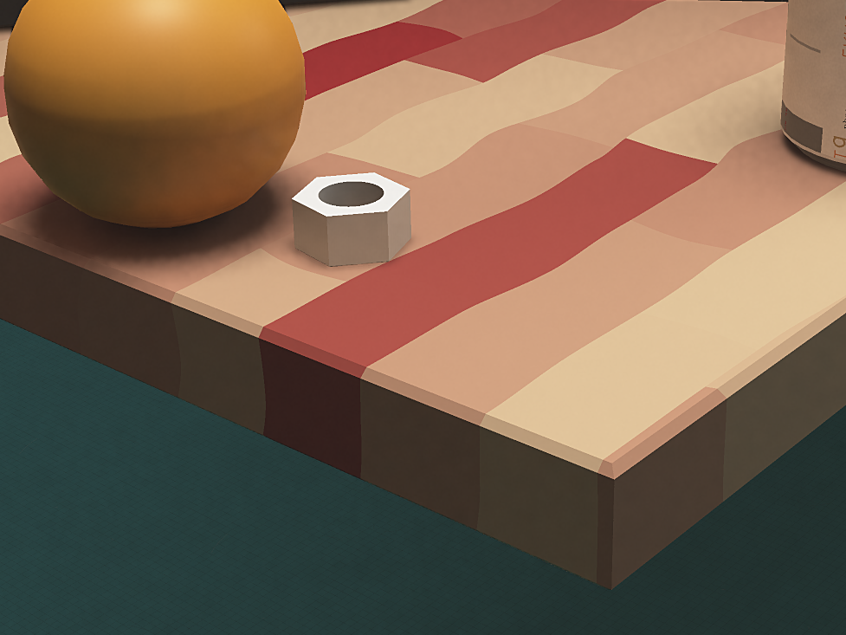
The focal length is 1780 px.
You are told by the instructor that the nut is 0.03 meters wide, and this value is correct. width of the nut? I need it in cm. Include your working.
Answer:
True size = 3.0 cm (your figure)
Answer: 3.0 cm
